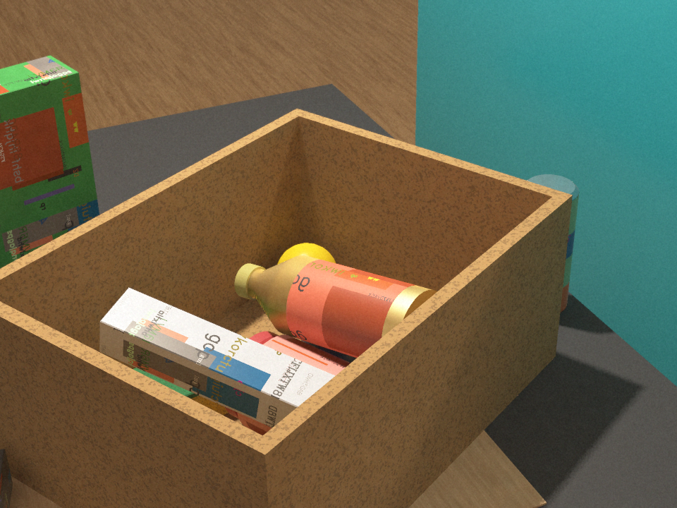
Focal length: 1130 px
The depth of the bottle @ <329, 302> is 0.894 meters.
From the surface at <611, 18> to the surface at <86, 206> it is 0.586 meters.
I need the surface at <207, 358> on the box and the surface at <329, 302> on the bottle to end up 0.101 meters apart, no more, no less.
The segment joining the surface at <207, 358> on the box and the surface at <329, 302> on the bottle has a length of 0.111 meters.
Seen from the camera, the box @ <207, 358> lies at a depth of 0.843 meters.
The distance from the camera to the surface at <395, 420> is 0.816 meters.
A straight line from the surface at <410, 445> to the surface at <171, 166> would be 0.643 meters long.
